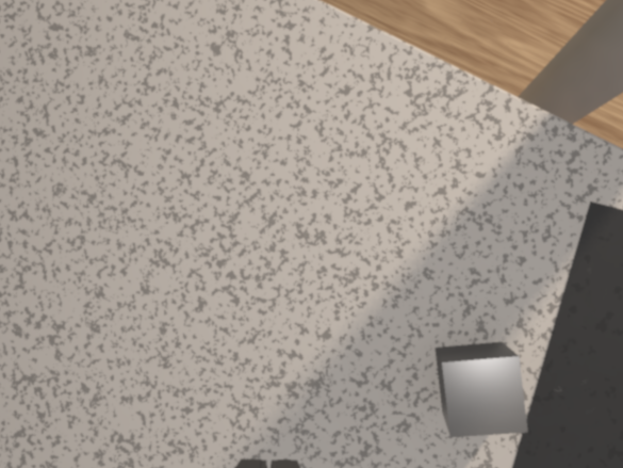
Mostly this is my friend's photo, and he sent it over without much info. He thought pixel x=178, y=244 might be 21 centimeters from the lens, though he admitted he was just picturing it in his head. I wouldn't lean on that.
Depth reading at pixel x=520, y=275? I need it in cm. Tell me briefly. 33 cm.
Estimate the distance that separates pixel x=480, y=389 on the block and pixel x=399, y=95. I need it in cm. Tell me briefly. Straight line: 19.2 cm.
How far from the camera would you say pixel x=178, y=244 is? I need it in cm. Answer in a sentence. It's roughly 36.3 cm from the lens.
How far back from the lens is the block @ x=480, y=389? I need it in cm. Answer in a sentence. The depth is 29.1 cm.
